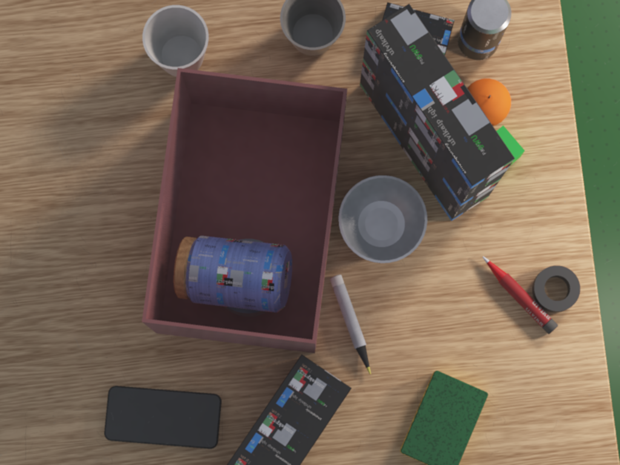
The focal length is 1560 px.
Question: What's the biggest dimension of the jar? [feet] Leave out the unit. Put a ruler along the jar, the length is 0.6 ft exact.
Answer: 0.6

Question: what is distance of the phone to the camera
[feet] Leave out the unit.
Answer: 8.3

